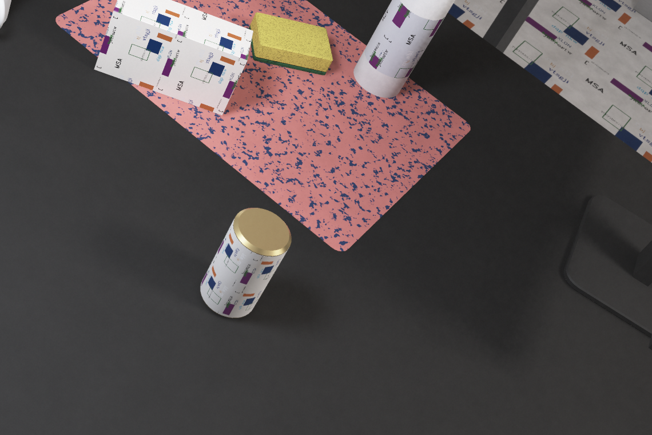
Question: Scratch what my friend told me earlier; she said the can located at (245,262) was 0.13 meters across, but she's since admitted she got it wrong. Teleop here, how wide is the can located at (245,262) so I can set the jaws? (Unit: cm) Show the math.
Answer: Distance ~ 115.5 cm
Edges: (218, 249), (271, 277)
Span in the image = sqrt((271 - 218)**2 + (277 - 249)**2) = 60 px
Focal length ~ 1080 px
True span = distance * span in the image / focal length = 115.5 * 60 / 1080 = 6.4 cm
